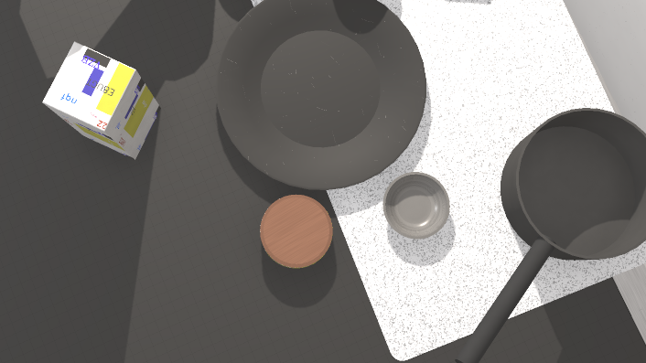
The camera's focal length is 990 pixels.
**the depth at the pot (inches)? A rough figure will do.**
47 in

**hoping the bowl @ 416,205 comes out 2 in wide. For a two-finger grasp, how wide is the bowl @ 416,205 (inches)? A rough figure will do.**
3 in

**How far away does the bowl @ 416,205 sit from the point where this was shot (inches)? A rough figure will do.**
47 in

